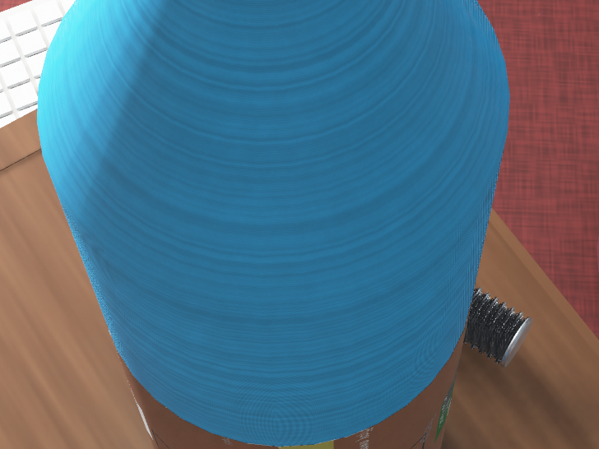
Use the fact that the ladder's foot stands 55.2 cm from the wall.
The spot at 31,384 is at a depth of 48.4 cm.
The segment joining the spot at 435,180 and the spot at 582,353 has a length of 26.1 cm.
